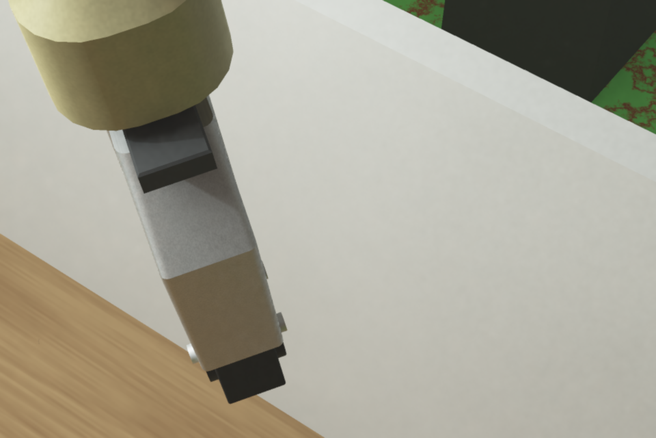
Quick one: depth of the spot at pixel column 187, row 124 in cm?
27.7 centimeters
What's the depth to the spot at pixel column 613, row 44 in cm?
185.3 centimeters
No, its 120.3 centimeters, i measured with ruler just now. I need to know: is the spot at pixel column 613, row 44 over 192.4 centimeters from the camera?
no
